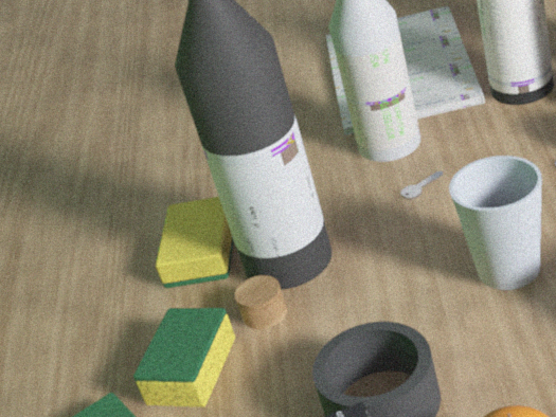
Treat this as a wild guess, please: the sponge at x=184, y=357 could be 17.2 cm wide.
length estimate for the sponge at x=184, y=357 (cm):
9.6
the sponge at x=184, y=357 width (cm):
6.6
